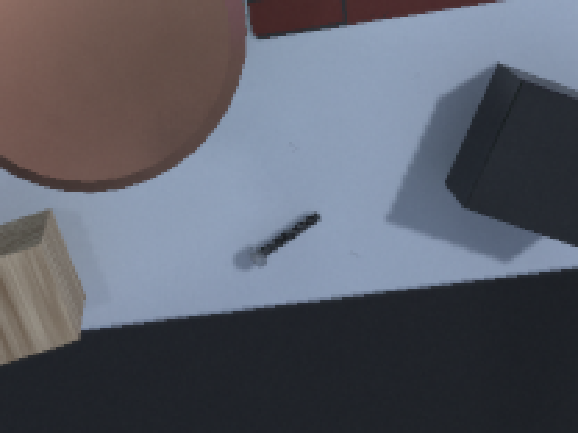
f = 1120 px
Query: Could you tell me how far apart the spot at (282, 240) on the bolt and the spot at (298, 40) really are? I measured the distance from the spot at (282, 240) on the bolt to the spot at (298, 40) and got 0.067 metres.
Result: 0.067 metres.
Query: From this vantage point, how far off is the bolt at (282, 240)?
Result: 0.378 metres.
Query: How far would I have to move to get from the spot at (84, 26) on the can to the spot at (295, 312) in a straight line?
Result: 1.067 metres.
